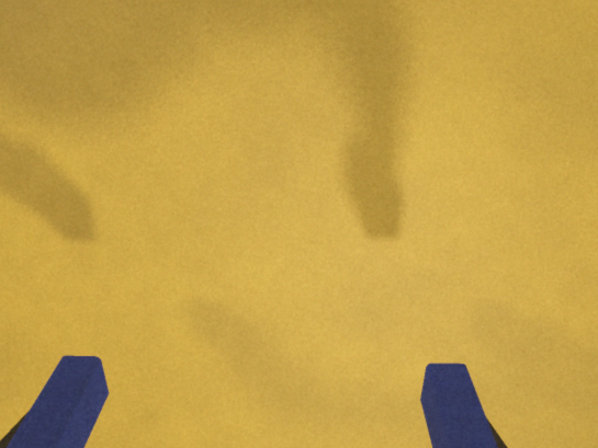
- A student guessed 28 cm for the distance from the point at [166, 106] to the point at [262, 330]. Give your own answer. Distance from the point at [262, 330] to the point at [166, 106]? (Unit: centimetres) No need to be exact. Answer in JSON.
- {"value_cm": 8}
